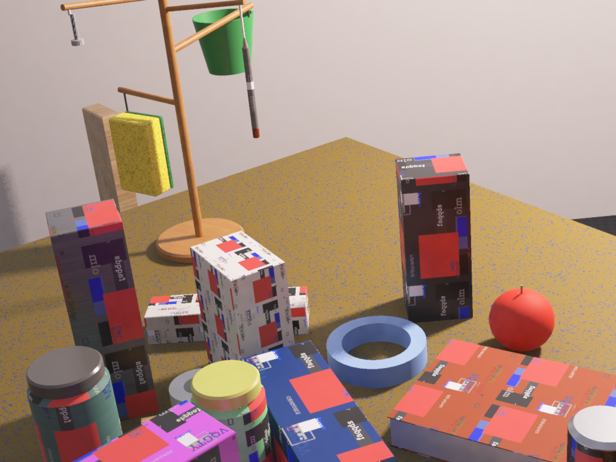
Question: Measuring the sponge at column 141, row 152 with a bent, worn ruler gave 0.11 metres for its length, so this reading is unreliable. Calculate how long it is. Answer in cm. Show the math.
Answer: Distance from the camera ~ 132.9 cm
Endpoints: (134, 112), (148, 194)
Size in pixels = sqrt((148 - 134)**2 + (194 - 112)**2) = 83 px
Focal length ~ 970 px
Real size = distance from the camera * size in pixels / focal length = 132.9 * 83 / 970 = 11.4 cm
